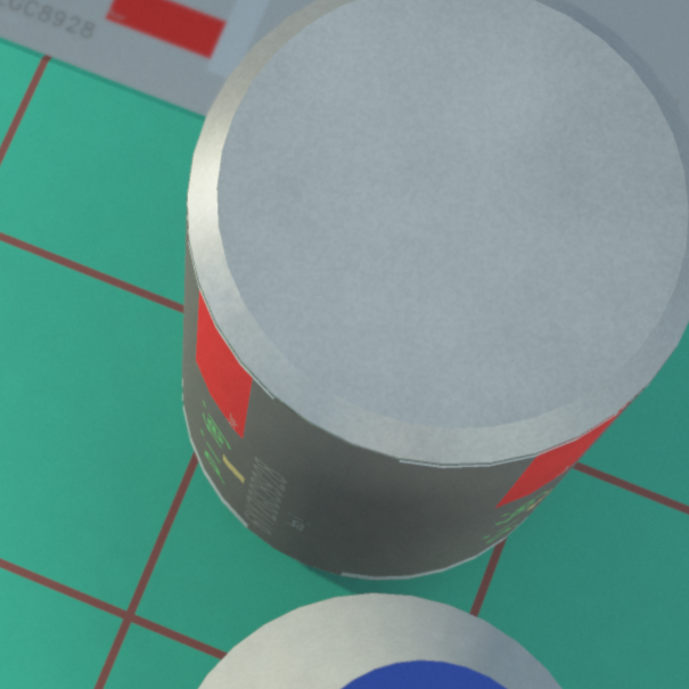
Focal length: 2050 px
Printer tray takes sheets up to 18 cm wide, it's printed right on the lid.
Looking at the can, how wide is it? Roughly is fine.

7 cm

